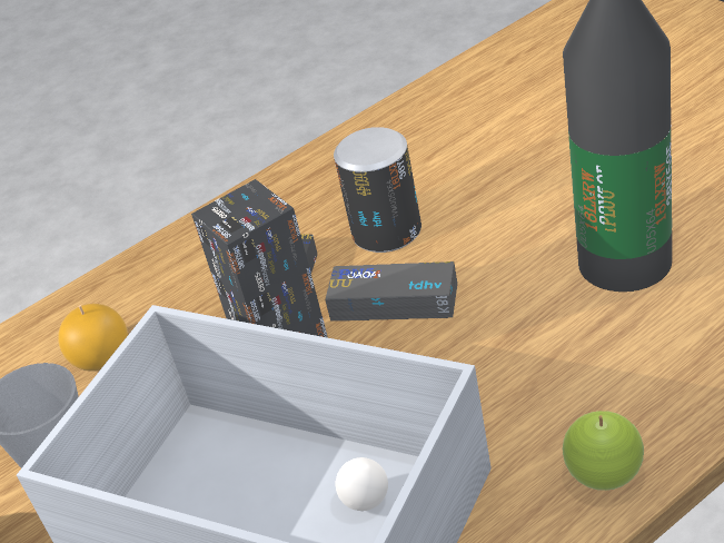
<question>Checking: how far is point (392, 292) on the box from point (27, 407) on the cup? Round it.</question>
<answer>about 35 cm</answer>
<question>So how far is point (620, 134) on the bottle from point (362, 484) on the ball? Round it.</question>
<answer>about 36 cm</answer>
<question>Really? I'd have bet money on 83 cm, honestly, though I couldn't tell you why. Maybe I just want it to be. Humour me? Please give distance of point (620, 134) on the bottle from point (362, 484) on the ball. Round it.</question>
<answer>about 36 cm</answer>
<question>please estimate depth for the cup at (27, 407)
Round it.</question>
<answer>about 108 cm</answer>
